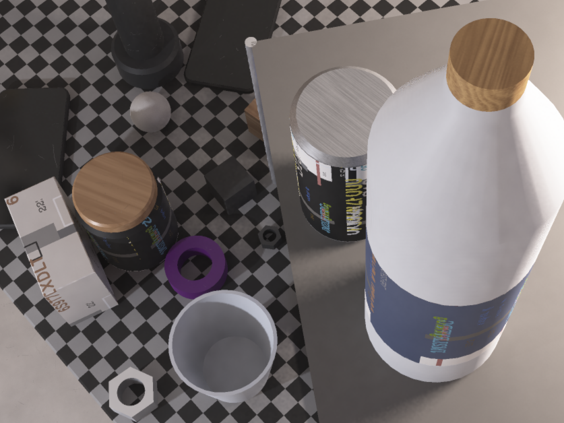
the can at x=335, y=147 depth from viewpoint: 552 millimeters
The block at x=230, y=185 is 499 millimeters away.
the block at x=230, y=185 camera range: 499 millimeters
